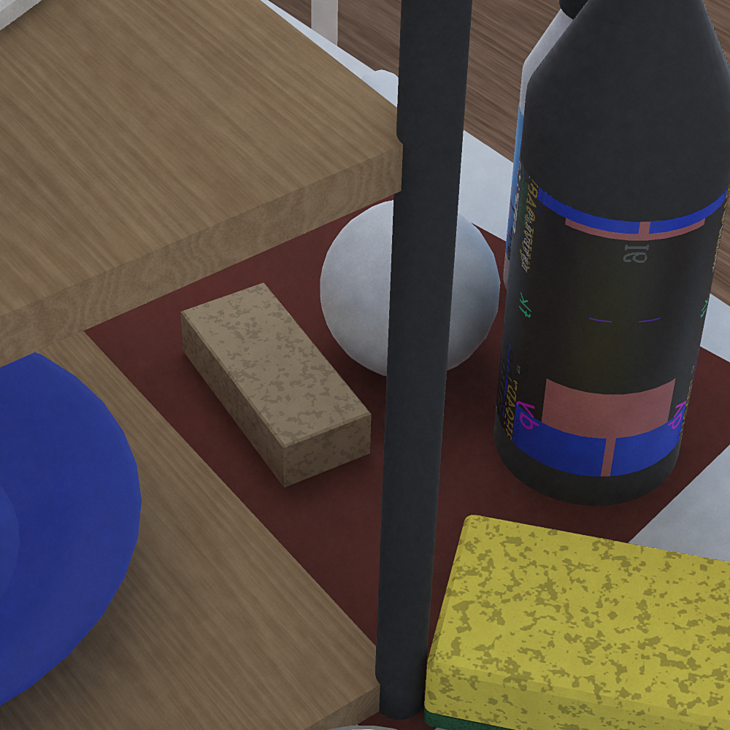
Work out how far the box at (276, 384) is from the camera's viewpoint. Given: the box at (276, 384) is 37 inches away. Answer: 37 inches.
